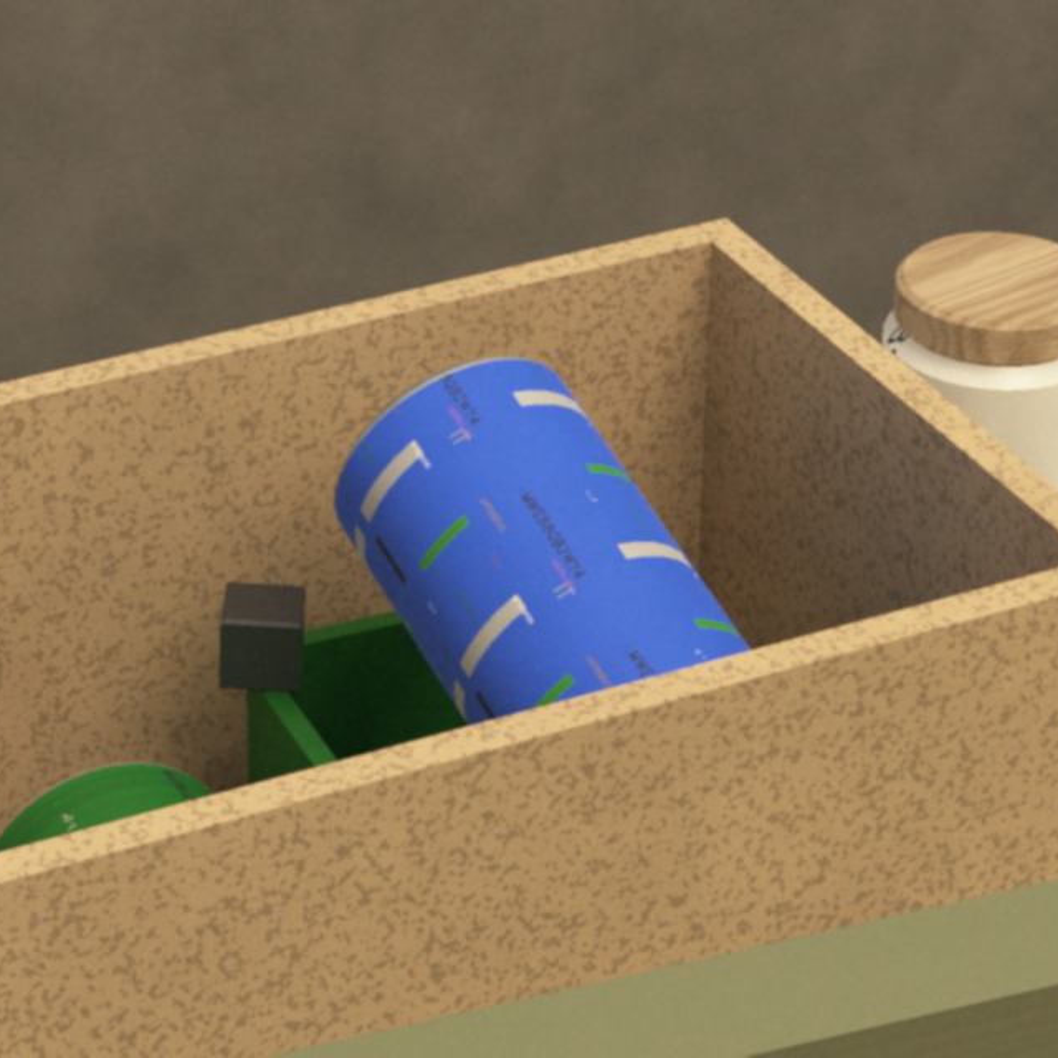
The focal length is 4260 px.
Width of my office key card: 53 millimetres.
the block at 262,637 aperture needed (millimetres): 21
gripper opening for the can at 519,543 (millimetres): 65
